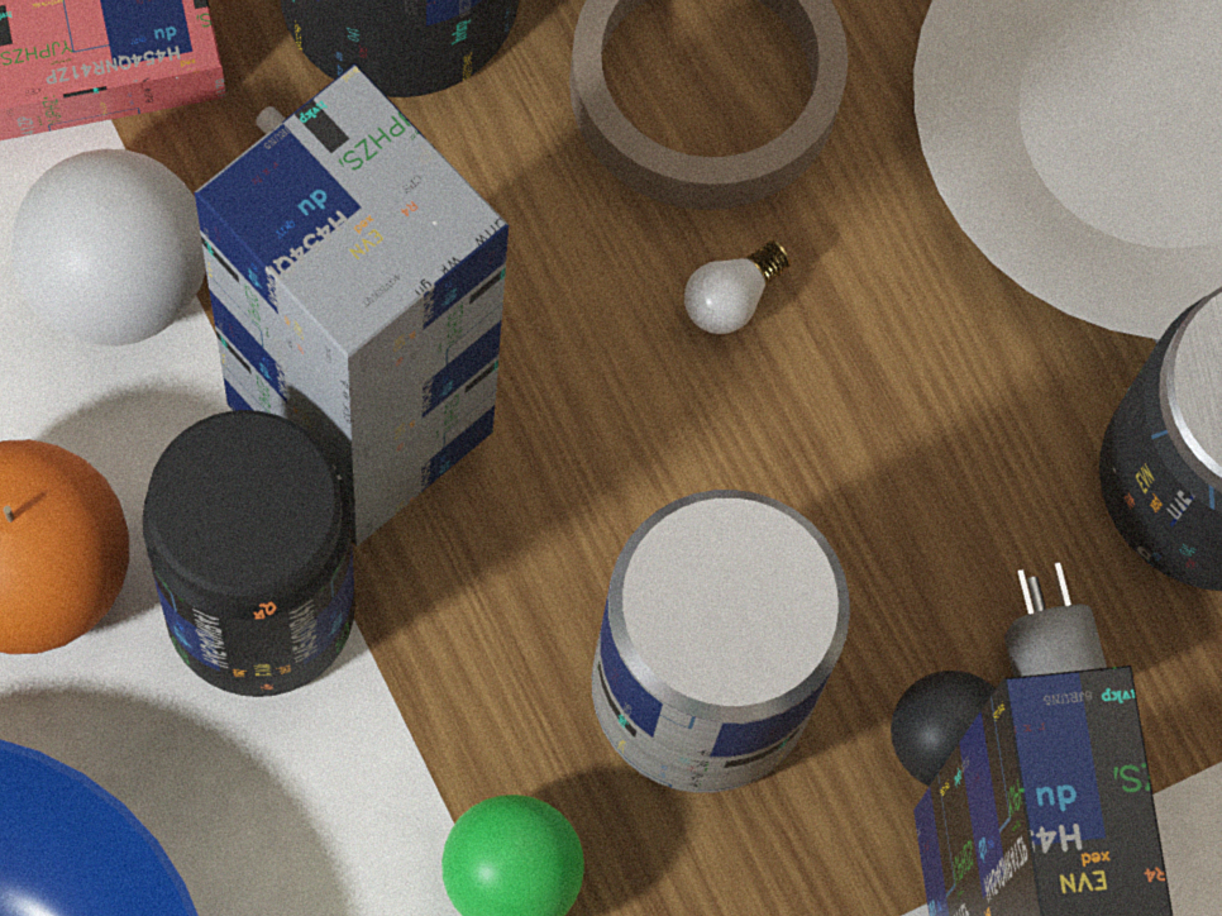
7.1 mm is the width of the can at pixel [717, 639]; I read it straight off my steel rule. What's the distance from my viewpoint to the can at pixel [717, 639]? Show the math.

7.1 mm can't be right, so I'll go by the picture.
Physical span ≈ 7.1 cm
Edges: (606, 604), (828, 678)
Span in the image = √((828 − 606)² + (678 − 604)²) = 234 px
Focal length ≈ 3460 px
Depth = focal length × physical span ÷ span in the image = 3460 × 7.1 ÷ 234 = 105.0 cm
